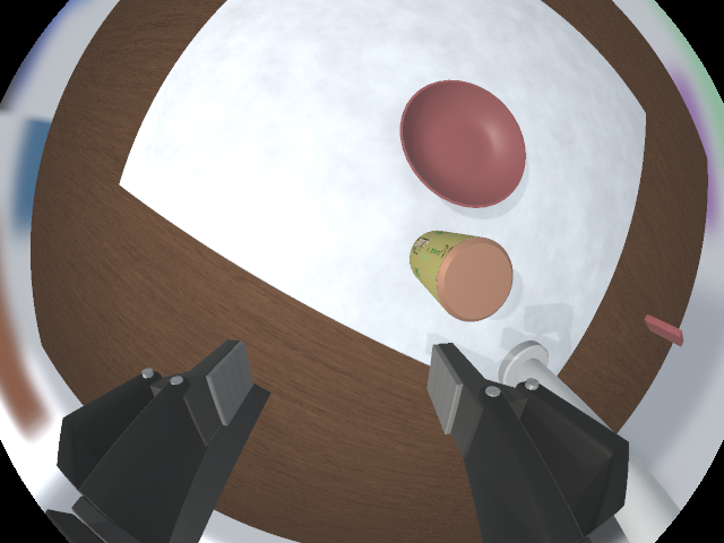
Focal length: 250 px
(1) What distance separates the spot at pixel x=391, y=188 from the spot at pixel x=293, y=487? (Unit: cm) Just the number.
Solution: 255.4
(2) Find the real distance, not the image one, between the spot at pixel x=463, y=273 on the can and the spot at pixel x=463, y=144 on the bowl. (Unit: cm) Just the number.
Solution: 18.5
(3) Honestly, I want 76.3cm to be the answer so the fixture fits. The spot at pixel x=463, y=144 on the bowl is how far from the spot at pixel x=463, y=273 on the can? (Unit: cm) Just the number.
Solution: 18.5
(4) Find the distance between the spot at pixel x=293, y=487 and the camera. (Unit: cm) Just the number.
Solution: 161.1
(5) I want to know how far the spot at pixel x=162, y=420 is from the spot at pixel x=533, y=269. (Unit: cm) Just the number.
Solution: 38.5
